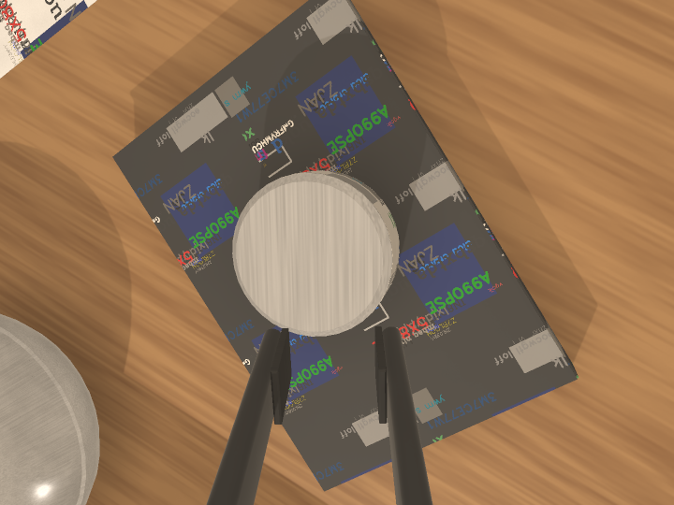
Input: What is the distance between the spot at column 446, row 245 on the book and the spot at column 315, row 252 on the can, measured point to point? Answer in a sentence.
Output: The vector from the spot at column 446, row 245 on the book to the spot at column 315, row 252 on the can has a length of 7.1 centimetres.
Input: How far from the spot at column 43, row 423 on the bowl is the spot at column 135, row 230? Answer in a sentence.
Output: Measured point to point, the spot at column 43, row 423 on the bowl and the spot at column 135, row 230 are 17.1 centimetres apart.
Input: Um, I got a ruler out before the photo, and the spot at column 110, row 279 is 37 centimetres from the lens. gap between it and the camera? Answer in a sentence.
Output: In camera coordinates, the spot at column 110, row 279 has a depth of 37 centimetres.
